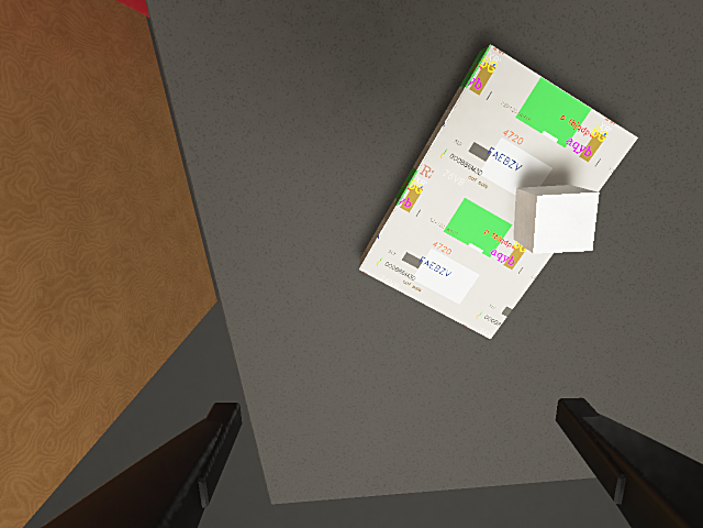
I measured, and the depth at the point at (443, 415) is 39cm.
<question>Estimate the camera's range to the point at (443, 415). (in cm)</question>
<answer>39</answer>
